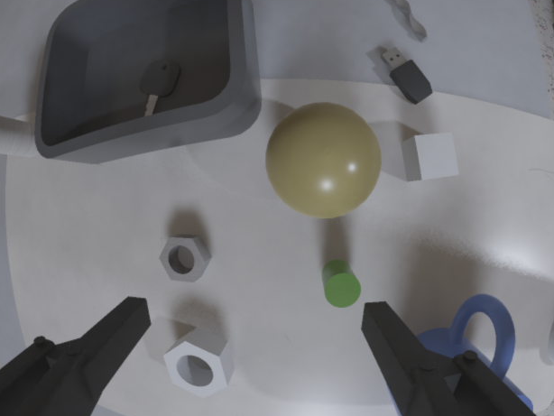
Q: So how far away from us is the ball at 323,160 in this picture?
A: around 10.4 cm
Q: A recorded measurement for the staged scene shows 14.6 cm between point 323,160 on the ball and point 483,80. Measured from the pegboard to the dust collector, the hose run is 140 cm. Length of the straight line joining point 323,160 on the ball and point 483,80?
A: 14.6 cm
